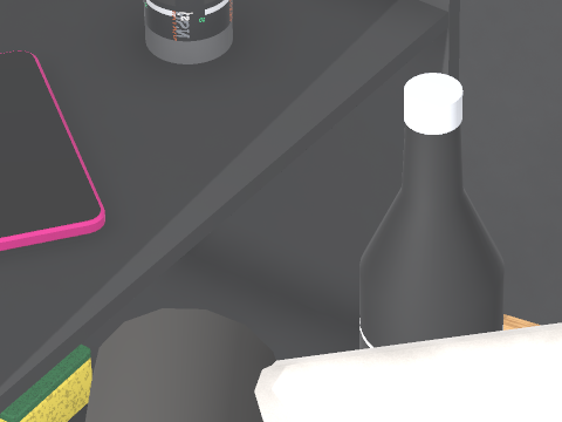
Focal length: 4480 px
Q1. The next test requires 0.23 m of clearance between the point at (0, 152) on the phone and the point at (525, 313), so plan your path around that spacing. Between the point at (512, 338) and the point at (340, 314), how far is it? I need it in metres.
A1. 0.56

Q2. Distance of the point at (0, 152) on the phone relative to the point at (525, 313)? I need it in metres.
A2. 0.81

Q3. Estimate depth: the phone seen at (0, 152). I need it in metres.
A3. 2.3

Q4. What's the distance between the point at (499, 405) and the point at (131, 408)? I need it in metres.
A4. 0.18

